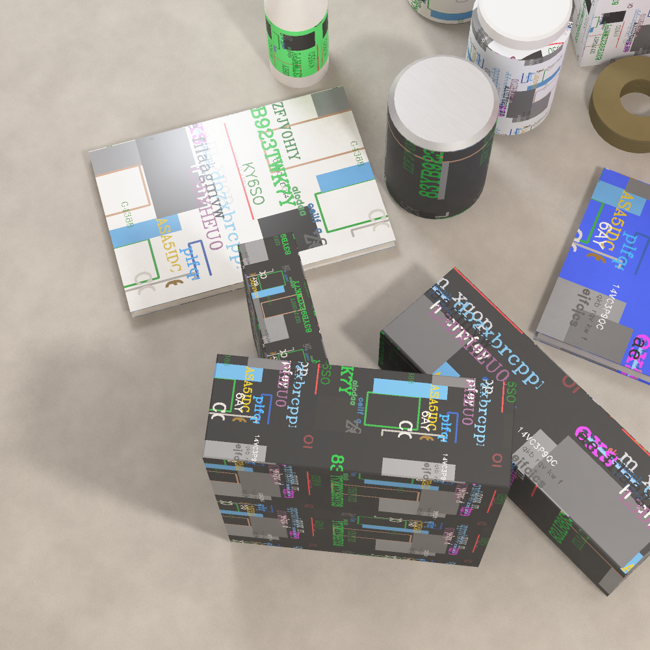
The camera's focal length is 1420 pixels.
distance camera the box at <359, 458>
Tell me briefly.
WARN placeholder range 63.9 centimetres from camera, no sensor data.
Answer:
76 centimetres or so.
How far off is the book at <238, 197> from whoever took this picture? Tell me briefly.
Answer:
Estimated at 102.9 centimetres.
